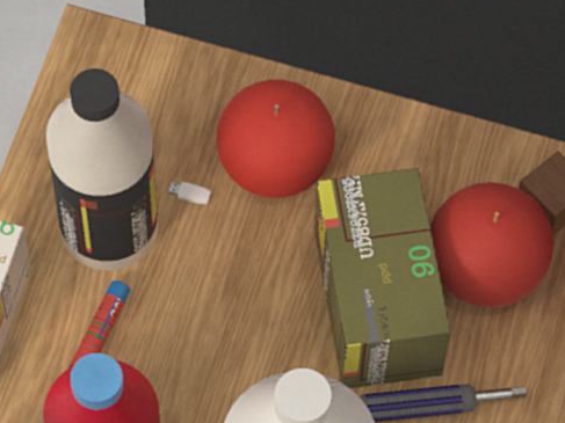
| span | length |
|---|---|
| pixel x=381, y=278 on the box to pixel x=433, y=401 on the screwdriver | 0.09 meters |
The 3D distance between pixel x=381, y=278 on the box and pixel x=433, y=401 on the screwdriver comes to 0.09 meters.
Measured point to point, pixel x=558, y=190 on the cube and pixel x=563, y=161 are 0.02 meters apart.
